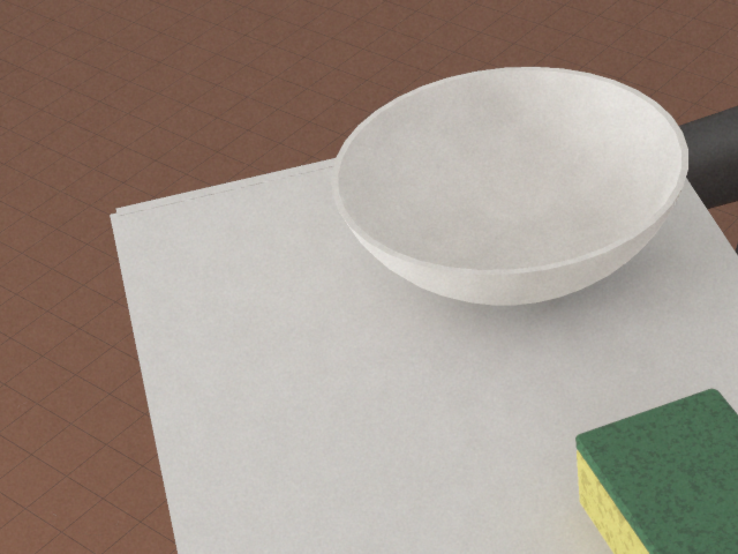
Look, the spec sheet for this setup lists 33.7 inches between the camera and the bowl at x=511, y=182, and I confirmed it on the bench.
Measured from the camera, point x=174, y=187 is 78.4 inches away.
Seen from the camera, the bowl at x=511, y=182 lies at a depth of 33.7 inches.
